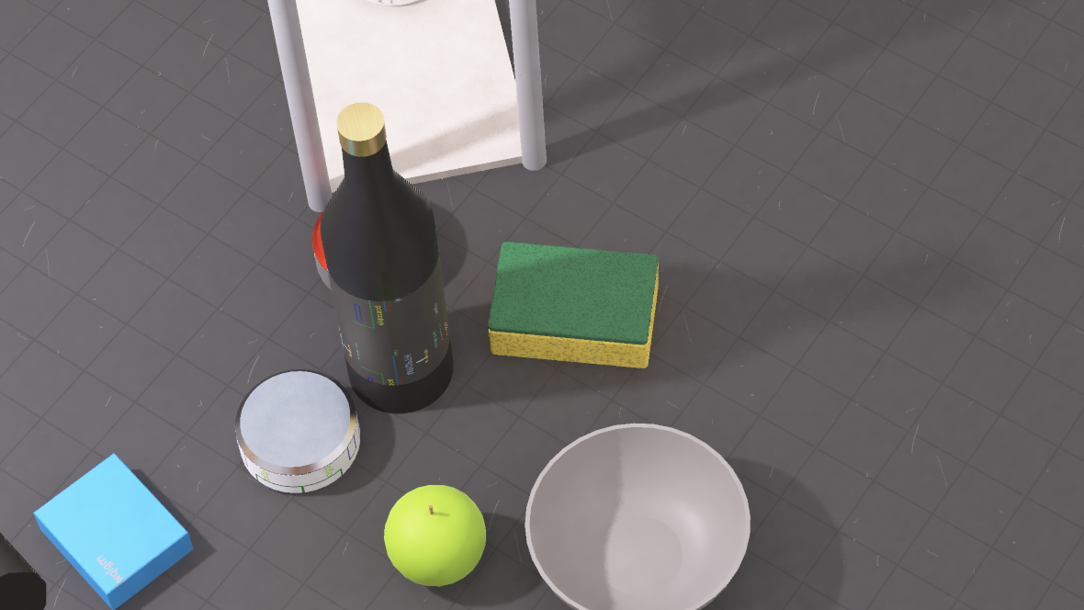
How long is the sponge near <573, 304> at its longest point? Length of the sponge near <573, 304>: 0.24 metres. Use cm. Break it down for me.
Actual size = 24.0 cm (given)
So the length is 24.0 cm.
